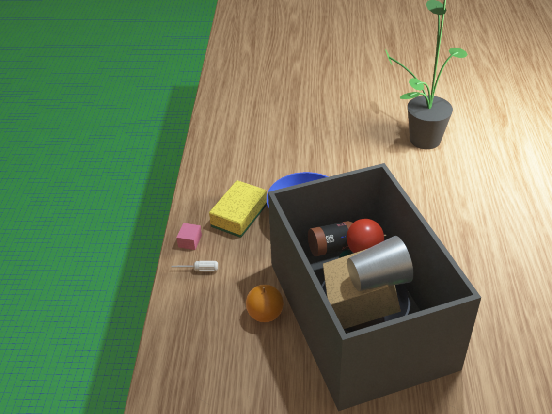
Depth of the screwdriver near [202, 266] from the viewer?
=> 1190 mm
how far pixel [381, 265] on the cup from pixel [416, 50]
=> 894 mm
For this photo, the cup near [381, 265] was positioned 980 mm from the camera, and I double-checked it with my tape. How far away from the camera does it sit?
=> 980 mm
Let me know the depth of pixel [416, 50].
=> 1719 mm
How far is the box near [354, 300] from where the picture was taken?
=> 1010 mm
